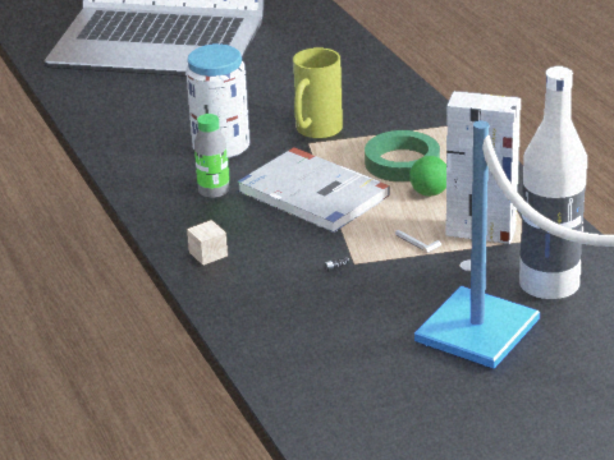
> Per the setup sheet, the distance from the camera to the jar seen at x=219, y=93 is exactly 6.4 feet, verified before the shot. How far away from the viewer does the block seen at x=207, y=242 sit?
roughly 5.9 feet
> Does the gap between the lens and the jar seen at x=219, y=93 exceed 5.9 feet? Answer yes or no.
yes
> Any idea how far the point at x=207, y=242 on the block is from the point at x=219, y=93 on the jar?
roughly 0.8 feet
